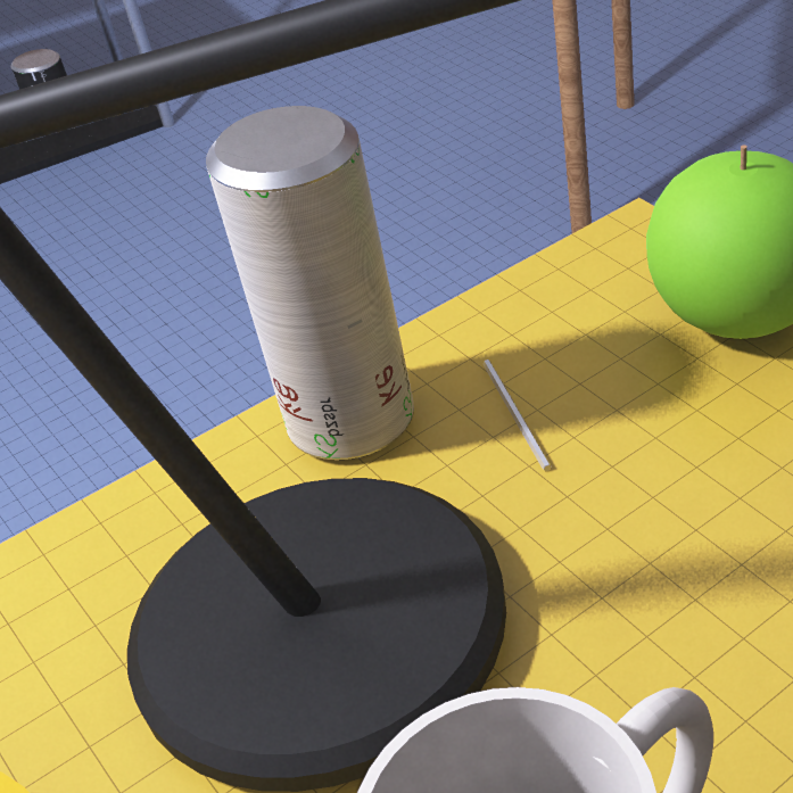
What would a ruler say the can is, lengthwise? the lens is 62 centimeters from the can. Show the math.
Depth ≈ 62.0 cm (your figure)
Edges: (269, 109), (373, 451)
Apparent size = √((373 − 269)² + (451 − 109)²) = 357 px
Focal length ≈ 1260 px
Physical size = depth × apparent size ÷ focal length = 62.0 × 357 ÷ 1260 = 17.6 cm
